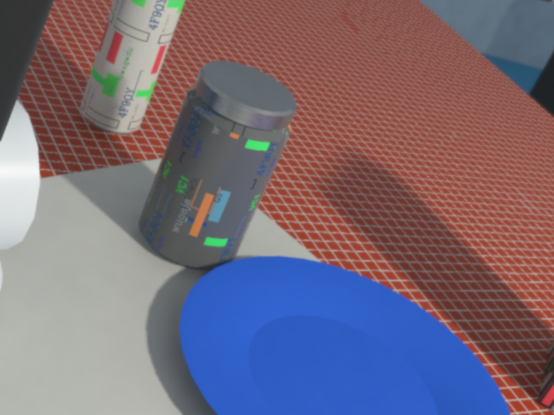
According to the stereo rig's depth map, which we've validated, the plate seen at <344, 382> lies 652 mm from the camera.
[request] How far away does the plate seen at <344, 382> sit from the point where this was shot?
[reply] 652 mm
